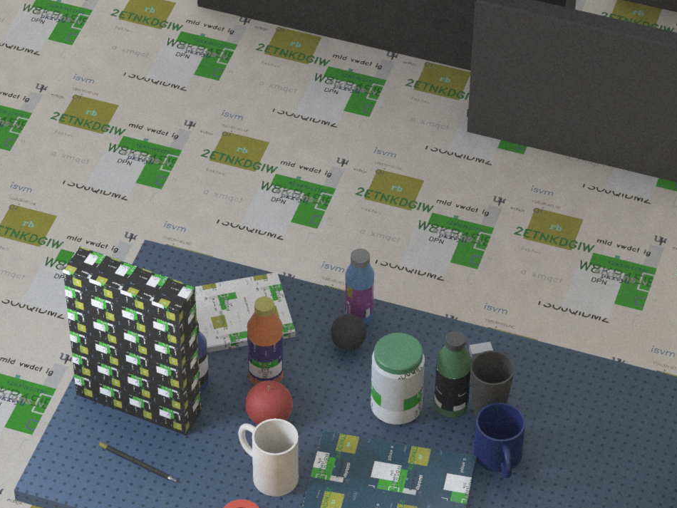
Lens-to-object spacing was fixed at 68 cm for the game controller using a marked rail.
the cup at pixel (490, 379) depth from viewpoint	400 cm.
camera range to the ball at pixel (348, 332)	406 cm.
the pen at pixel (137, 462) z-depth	394 cm.
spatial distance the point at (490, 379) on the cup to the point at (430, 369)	12 cm.
